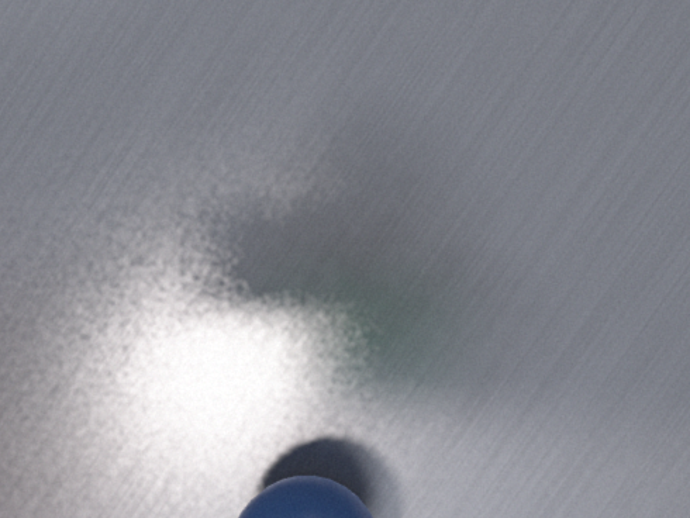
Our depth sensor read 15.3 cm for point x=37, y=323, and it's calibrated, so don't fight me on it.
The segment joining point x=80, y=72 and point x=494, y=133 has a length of 8.8 cm.
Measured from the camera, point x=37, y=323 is 15.3 cm away.
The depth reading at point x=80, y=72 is 14.8 cm.
